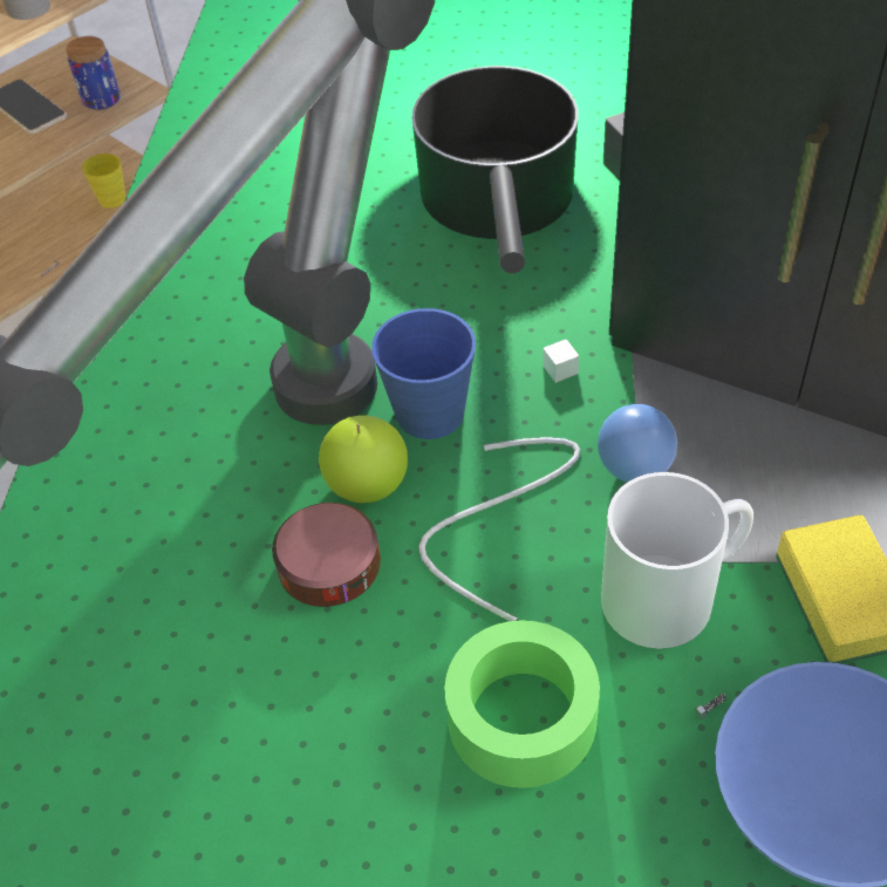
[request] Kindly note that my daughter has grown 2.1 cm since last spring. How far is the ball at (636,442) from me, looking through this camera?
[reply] 101.4 cm
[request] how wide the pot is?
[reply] 19.4 cm
